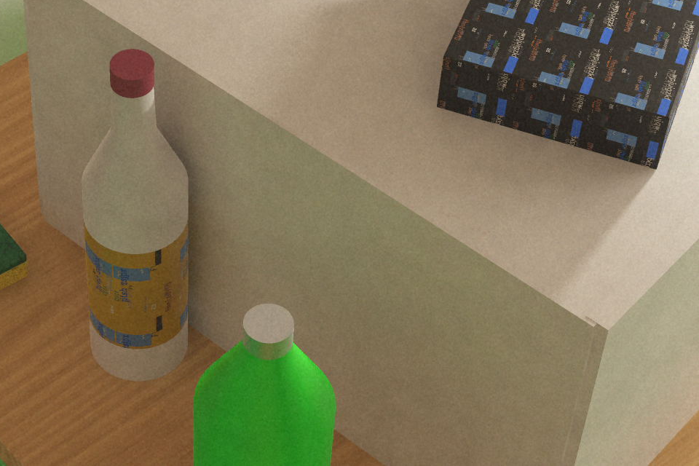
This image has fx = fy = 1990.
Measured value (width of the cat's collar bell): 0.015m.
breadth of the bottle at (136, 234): 0.07m
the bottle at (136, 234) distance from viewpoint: 1.4m
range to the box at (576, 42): 1.31m
